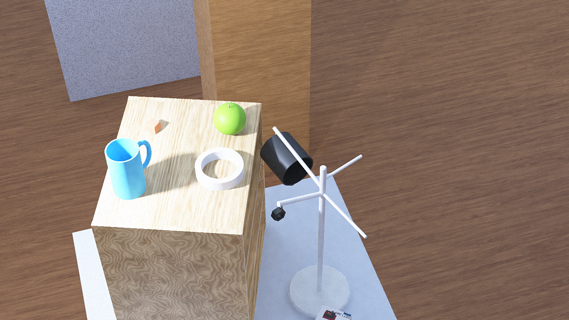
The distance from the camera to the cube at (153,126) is 1.9 m.
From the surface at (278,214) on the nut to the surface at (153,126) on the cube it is 0.3 m.
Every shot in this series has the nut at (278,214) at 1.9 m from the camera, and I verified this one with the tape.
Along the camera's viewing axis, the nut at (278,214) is 1.9 m out.
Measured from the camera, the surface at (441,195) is 3.5 m away.
